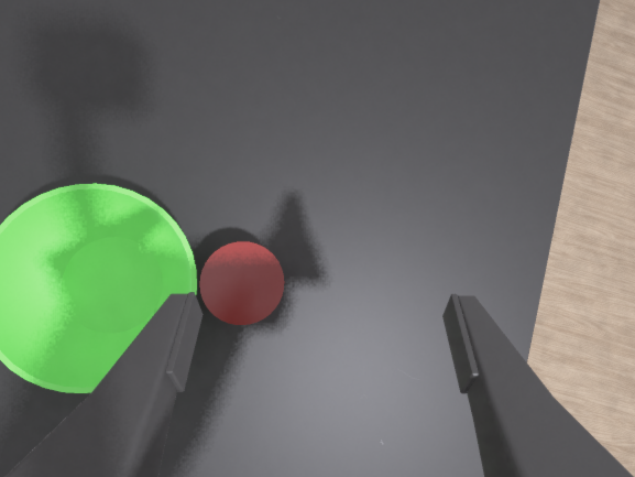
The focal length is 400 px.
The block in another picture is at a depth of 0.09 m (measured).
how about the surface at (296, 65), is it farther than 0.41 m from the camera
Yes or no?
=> No.
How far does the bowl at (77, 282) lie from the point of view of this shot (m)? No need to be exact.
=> Maybe 0.25 m.
